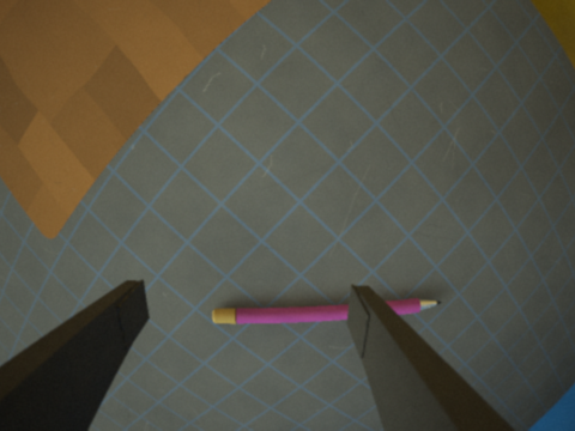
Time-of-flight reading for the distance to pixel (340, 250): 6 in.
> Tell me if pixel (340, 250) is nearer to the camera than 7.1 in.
yep
